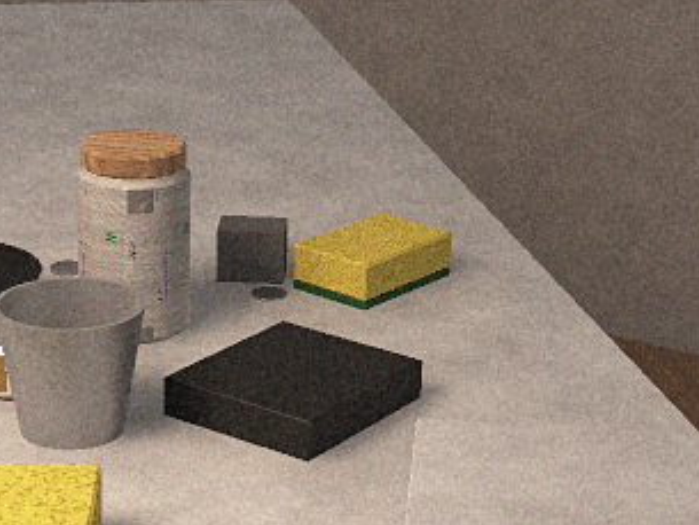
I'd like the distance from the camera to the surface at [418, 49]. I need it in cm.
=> Around 357.6cm.
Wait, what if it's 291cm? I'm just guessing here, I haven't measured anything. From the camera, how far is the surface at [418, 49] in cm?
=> Roughly 357.6cm from the viewpoint.
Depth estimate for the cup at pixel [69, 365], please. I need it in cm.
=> Estimated at 109.1cm.
